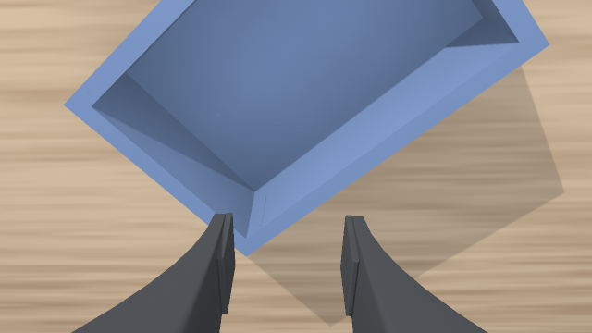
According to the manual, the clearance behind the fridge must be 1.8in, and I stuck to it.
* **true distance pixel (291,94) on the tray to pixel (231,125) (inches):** 1.1
